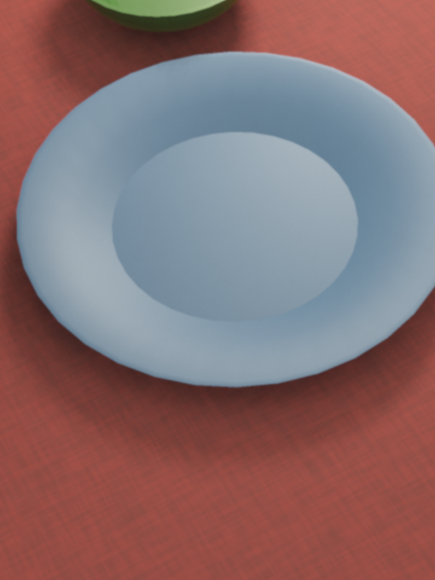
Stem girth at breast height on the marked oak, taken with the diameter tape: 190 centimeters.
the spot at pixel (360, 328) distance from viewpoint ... 66.5 centimeters
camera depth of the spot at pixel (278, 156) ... 74.7 centimeters
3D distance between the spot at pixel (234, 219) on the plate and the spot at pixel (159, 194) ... 4.3 centimeters
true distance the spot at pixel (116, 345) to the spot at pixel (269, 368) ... 7.3 centimeters
